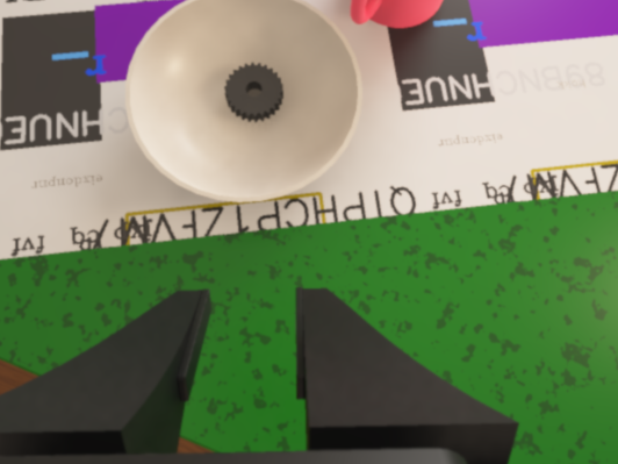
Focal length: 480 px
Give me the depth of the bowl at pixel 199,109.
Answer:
33.9cm
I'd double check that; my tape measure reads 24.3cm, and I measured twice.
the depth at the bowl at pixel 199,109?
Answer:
24.3cm
